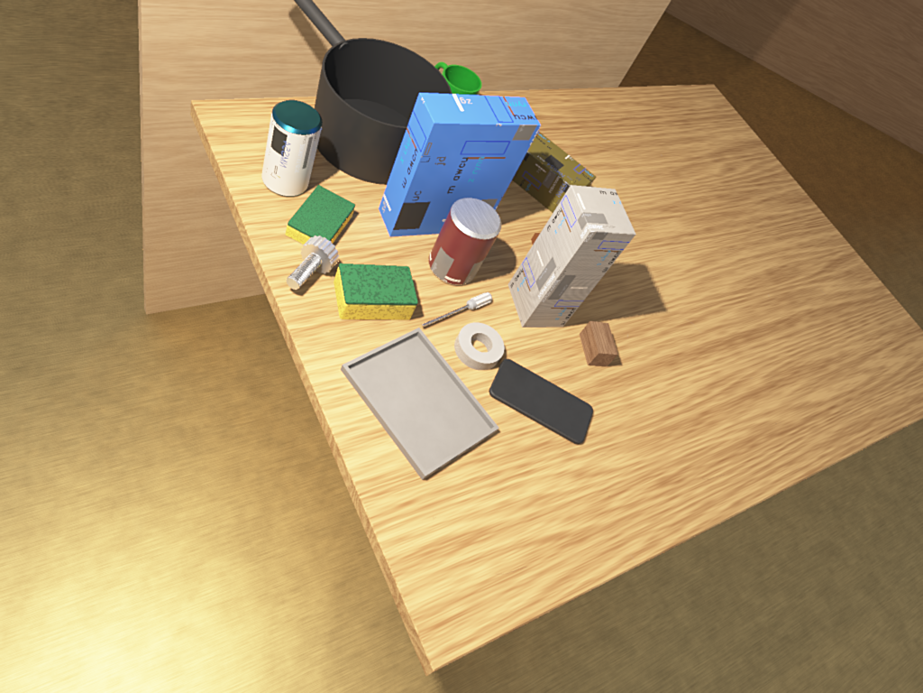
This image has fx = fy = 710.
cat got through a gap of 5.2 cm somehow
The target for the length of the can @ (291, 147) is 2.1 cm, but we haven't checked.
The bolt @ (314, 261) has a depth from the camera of 92.1 cm.
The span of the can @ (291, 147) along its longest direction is 13.1 cm.
